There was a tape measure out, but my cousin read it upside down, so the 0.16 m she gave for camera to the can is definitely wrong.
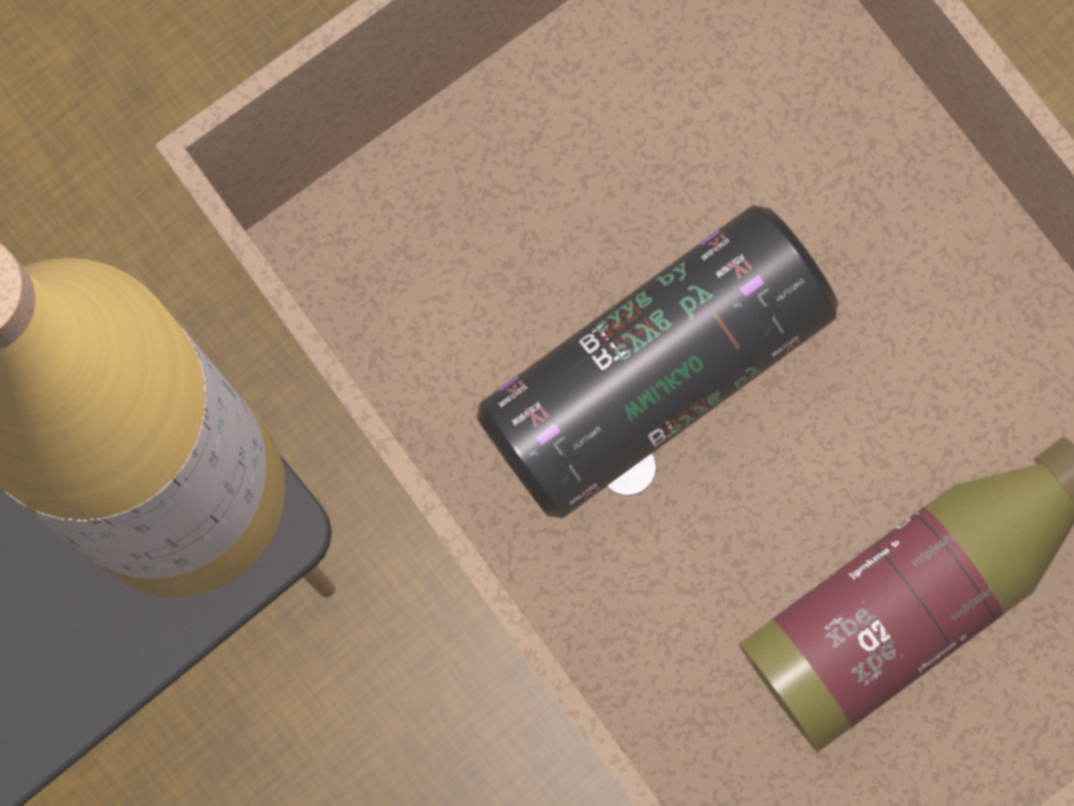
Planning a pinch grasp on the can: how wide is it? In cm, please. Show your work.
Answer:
Distance ~ 137.9 cm
Endpoints: (618, 303), (701, 417)
Apparent size = sqrt((701 - 618)**2 + (417 - 303)**2) = 141 px
Focal length ~ 3740 px
True size = distance * apparent size / focal length = 137.9 * 141 / 3740 = 5.2 cm
